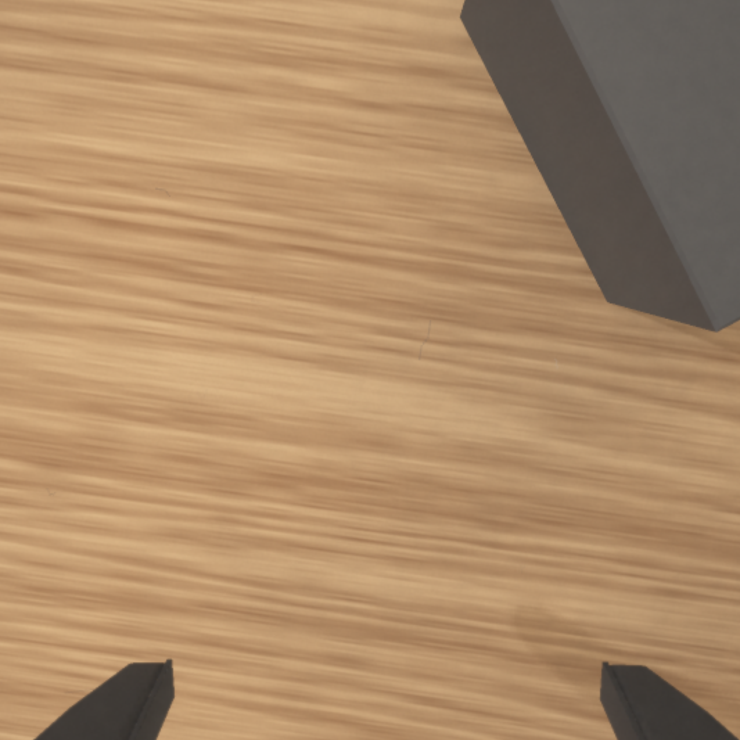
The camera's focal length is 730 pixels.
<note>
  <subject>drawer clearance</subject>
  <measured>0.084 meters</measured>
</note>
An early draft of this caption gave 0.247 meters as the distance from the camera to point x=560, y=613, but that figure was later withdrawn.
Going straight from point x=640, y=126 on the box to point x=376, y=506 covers 0.124 meters.
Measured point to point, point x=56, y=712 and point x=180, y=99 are 0.183 meters apart.
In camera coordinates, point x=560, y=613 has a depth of 0.211 meters.
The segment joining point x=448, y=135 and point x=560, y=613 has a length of 0.138 meters.
